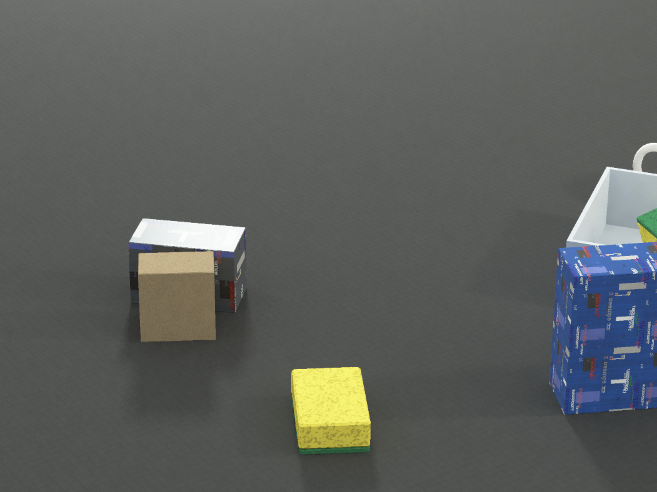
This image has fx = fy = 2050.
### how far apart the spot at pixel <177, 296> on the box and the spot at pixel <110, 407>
0.16 m

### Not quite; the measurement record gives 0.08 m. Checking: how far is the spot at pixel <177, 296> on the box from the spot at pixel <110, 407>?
0.08 m

